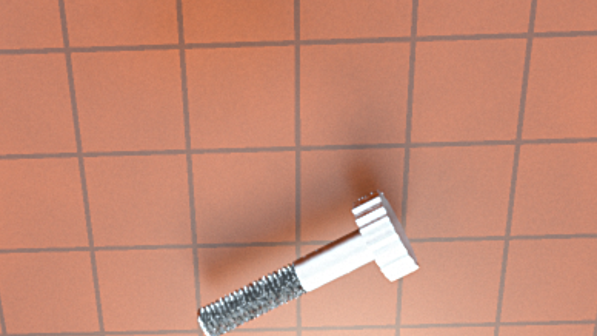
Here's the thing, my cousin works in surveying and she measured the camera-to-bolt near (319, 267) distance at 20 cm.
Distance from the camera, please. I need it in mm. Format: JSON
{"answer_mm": 200}

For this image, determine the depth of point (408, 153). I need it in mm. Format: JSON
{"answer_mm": 204}

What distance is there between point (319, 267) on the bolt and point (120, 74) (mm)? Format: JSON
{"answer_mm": 62}

